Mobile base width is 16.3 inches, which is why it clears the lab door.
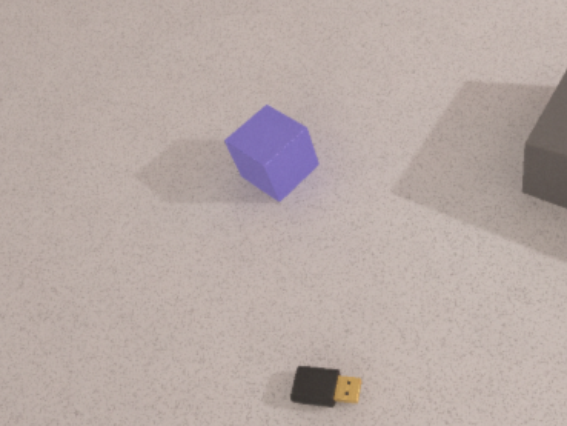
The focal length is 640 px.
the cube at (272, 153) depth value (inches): 15.7
